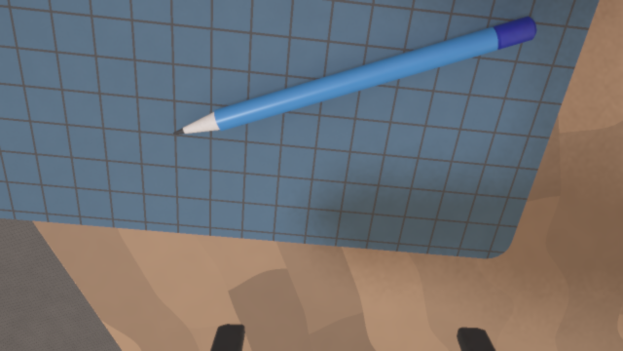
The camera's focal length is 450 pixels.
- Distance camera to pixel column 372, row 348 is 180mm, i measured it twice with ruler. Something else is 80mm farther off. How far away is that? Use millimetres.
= 260
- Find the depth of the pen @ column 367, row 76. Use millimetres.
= 125
